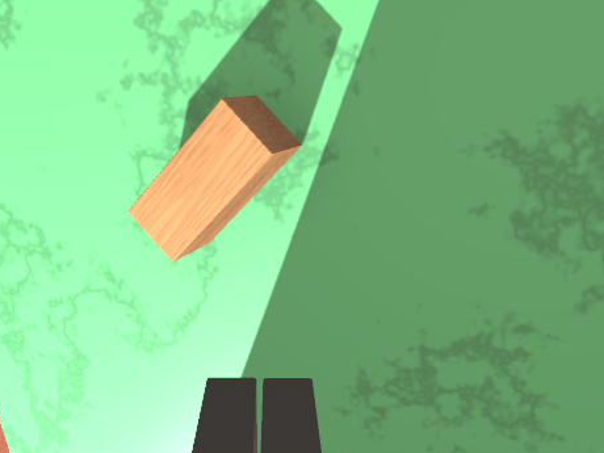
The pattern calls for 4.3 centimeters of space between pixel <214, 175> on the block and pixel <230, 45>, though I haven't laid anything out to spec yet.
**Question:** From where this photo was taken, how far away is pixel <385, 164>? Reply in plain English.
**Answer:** Pixel <385, 164> sits 34.4 centimeters from the camera.

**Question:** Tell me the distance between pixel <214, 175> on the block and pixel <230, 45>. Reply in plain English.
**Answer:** The segment joining pixel <214, 175> on the block and pixel <230, 45> has a length of 8.1 centimeters.

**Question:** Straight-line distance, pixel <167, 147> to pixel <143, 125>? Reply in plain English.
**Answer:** A straight line from pixel <167, 147> to pixel <143, 125> would be 2.1 centimeters long.

